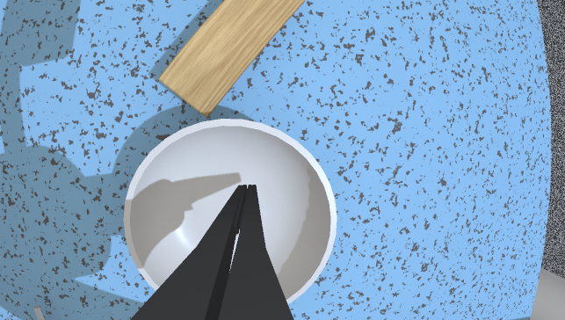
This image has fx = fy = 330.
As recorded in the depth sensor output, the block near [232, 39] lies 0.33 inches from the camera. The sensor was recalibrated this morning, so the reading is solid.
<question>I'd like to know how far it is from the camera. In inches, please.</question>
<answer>I think there's been a mix-up: it looks like 5.5 inches, not 0.33 inches.</answer>
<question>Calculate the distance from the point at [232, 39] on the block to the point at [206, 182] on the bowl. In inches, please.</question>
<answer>About 2.8 inches</answer>
